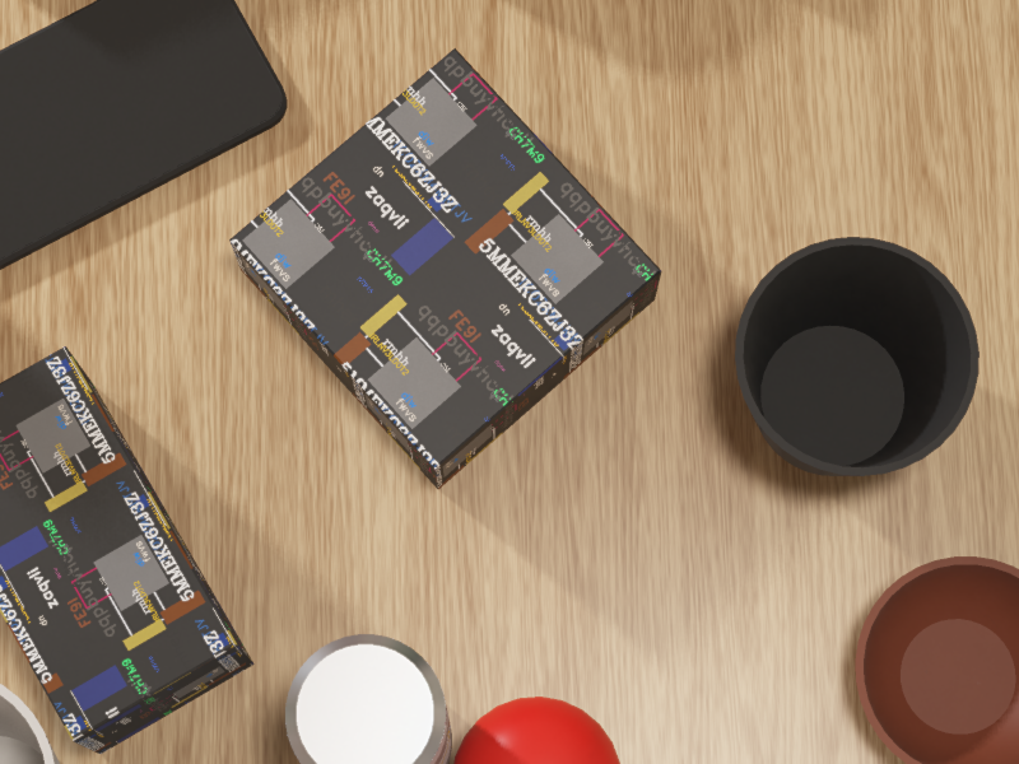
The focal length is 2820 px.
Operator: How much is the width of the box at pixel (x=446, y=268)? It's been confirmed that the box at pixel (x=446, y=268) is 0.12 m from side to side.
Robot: 0.12 m
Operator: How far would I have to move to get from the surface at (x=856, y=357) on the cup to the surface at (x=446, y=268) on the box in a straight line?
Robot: 0.17 m
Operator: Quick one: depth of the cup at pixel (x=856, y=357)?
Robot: 1.12 m
